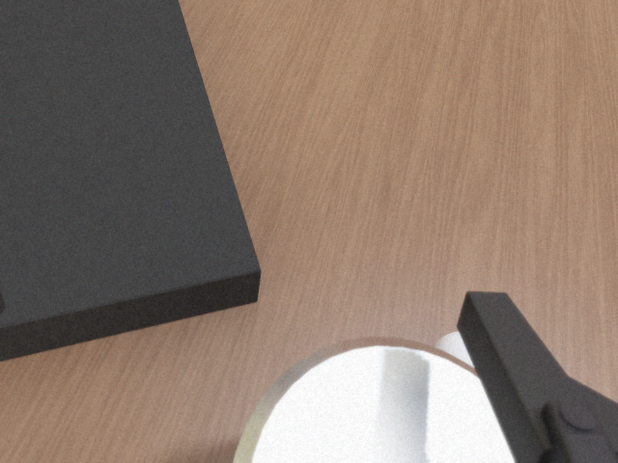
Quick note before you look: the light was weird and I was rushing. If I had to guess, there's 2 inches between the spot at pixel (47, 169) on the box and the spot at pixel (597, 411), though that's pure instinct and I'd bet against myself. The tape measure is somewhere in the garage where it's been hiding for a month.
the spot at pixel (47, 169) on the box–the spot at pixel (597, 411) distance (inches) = 9
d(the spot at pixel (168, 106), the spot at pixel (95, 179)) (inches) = 2
